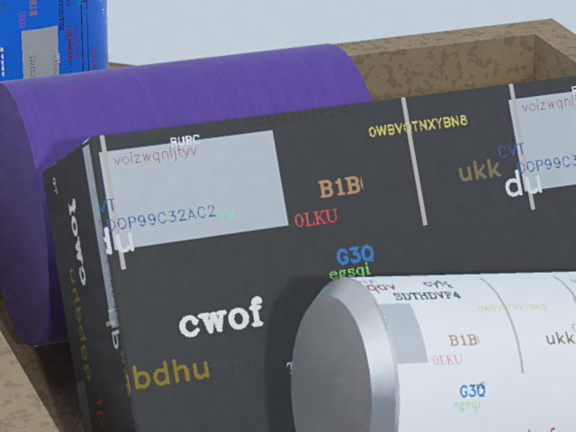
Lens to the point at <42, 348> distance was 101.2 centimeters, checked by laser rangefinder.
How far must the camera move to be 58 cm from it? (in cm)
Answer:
Going by the figure you gave, it's 43.2 cm.
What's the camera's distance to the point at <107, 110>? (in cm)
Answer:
The depth is 93.4 cm.
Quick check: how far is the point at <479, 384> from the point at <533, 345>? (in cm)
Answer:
2.4 cm
